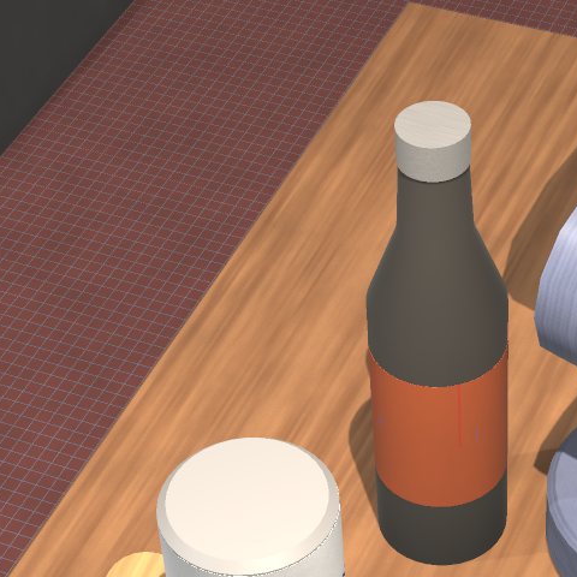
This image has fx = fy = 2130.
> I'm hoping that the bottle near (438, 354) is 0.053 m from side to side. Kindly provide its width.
Approx. 0.059 m.
